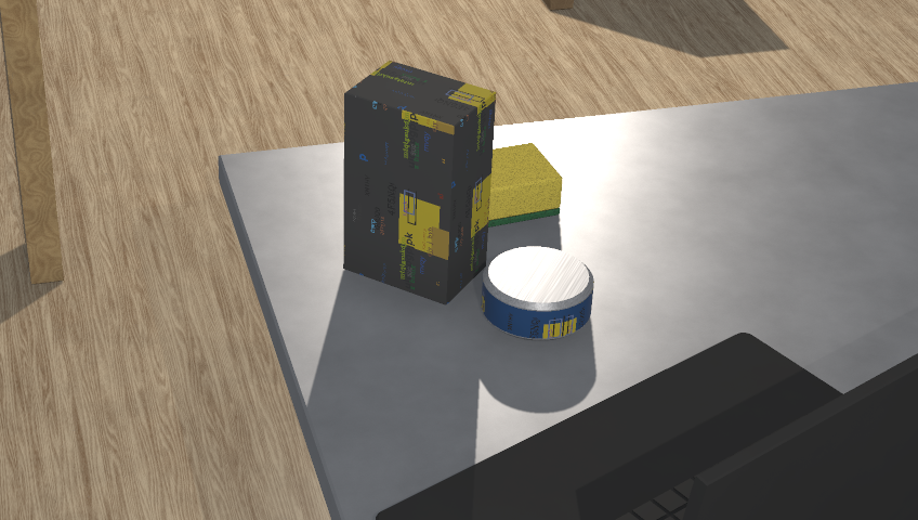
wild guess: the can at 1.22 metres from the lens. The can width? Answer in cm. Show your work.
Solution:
Distance ~ 132.9 cm
Edge pixels: (482, 288), (591, 299)
Span in the image = sqrt((591 - 482)**2 + (299 - 288)**2) = 110 px
Focal length ~ 1760 px
Real span = distance * span in the image / focal length = 132.9 * 110 / 1760 = 8.3 cm
